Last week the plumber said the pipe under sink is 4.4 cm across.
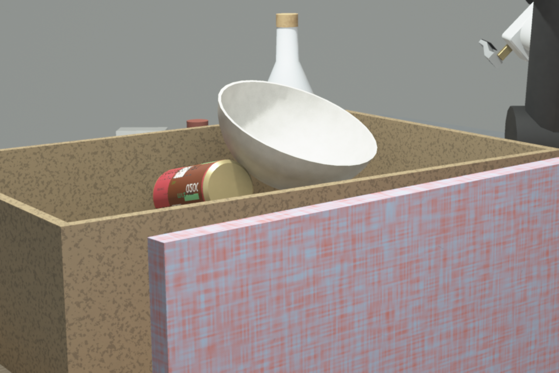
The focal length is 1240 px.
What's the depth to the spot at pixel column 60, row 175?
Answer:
145.9 cm
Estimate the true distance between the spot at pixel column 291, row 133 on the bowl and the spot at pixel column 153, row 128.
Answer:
171.6 cm
